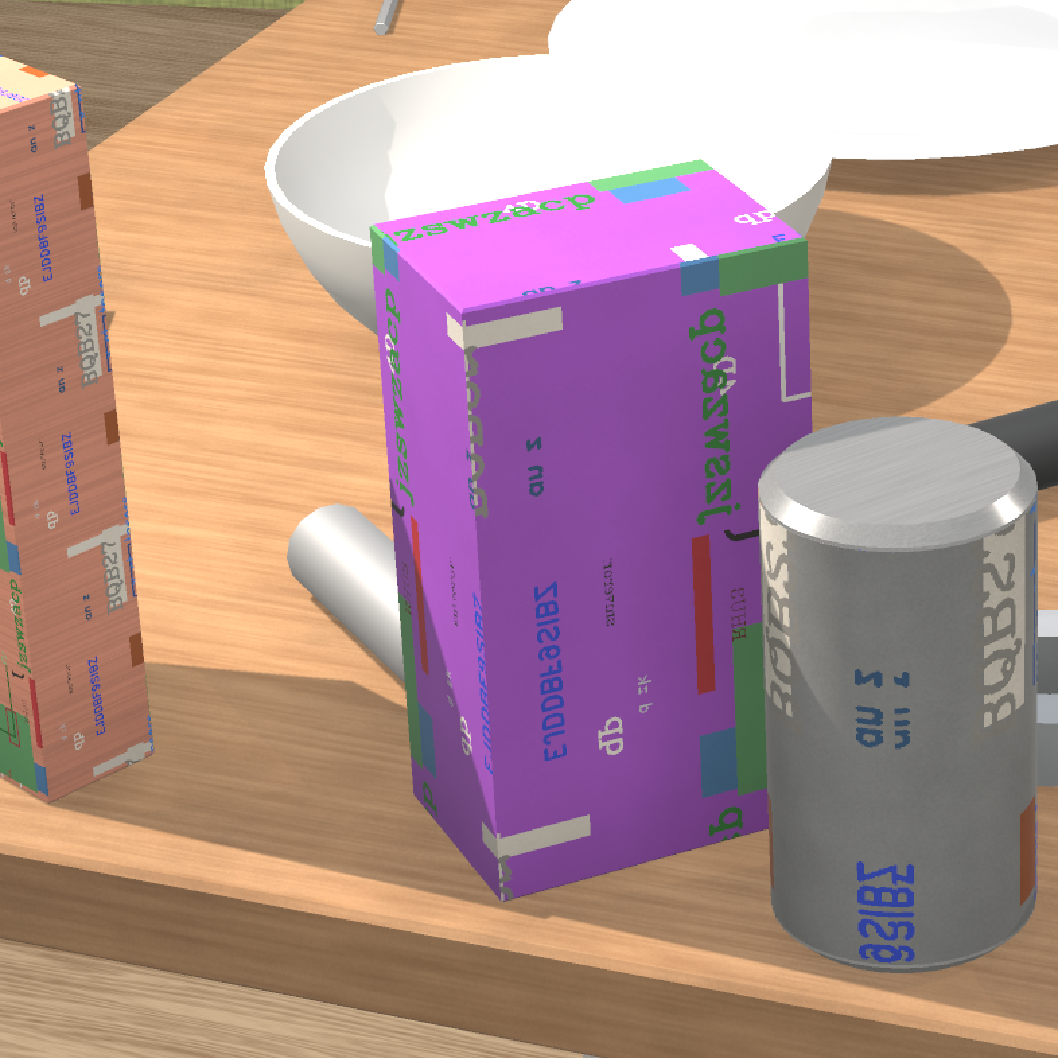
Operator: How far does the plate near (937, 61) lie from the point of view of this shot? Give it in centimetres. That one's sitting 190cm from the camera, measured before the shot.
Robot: 190 cm, going by the figure you gave.
